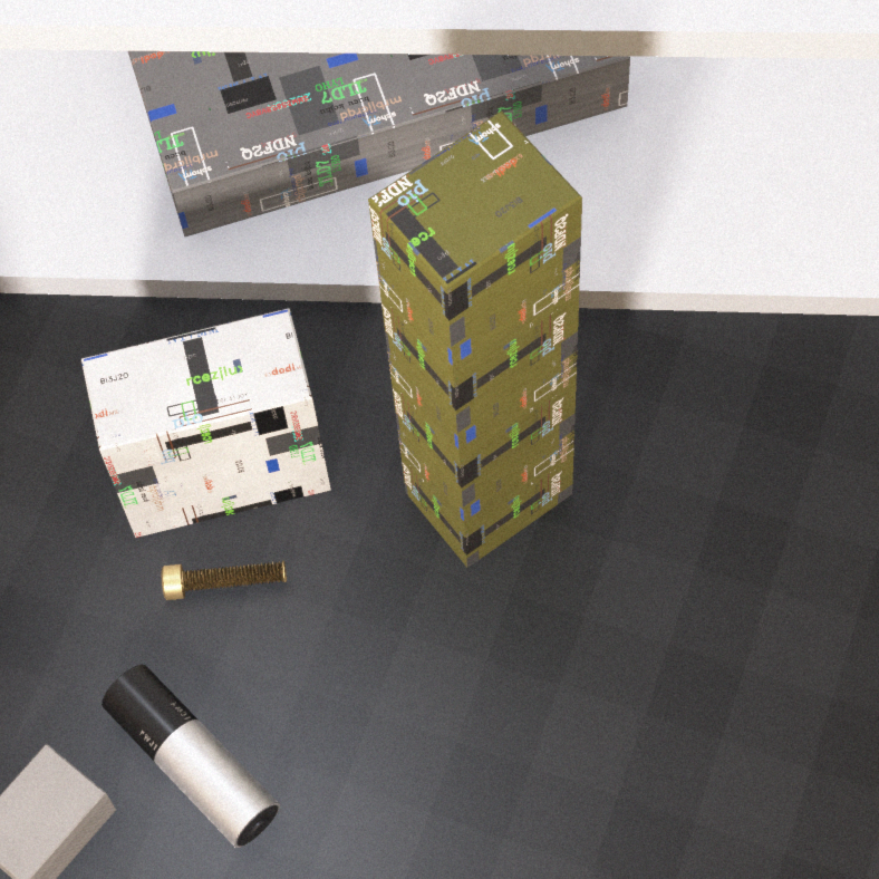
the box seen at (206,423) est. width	2.9 inches
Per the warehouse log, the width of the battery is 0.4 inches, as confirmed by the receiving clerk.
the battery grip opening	0.4 inches
